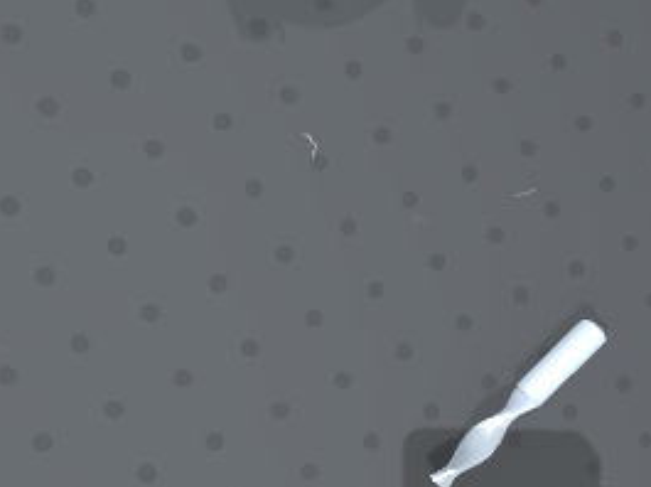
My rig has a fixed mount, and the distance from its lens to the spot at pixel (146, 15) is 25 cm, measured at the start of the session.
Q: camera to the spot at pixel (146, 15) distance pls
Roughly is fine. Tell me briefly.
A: From what you told me, 25 cm.
